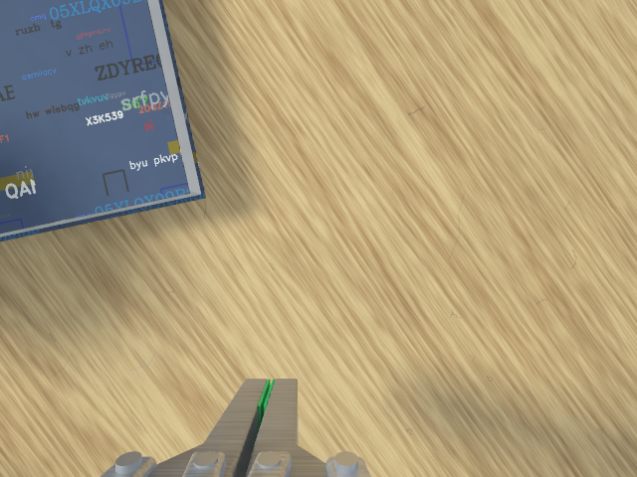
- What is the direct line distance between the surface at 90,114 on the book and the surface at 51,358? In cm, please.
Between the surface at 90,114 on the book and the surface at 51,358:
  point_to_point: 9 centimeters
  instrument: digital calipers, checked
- 9 cm
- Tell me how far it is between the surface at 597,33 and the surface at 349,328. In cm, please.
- 14.1 cm
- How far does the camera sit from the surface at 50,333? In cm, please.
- 12.9 cm
